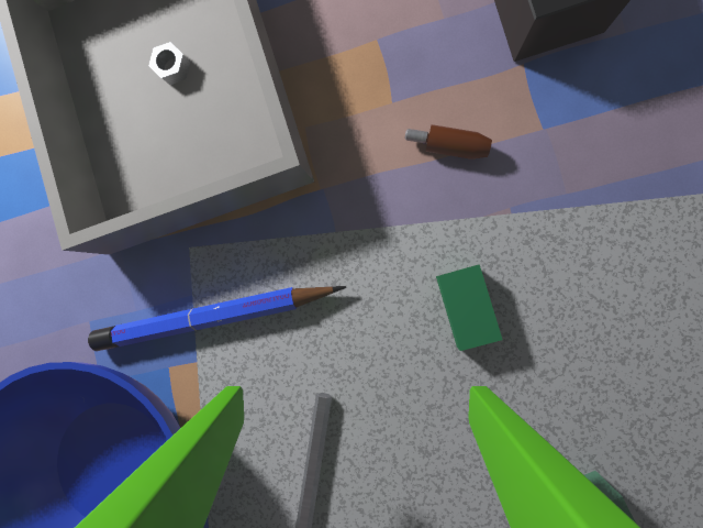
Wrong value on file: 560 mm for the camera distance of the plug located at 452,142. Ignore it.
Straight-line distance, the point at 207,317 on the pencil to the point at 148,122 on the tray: 107 mm.
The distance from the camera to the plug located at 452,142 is 200 mm.
